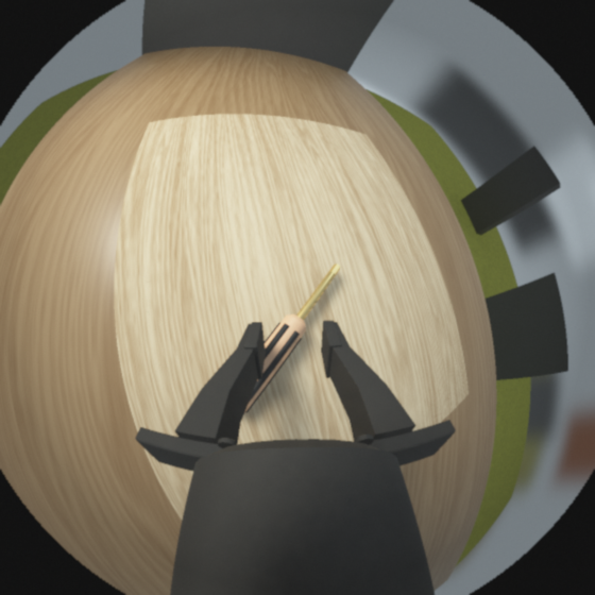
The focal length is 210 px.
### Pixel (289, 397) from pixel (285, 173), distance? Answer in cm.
They're about 21.1cm apart.

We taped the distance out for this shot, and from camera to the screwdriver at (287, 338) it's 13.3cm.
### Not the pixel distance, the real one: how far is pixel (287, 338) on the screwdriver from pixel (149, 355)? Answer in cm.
Straight line: 9.7cm.

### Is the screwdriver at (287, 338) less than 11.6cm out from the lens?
No.

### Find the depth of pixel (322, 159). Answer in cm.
The camera is 22.1cm from pixel (322, 159).

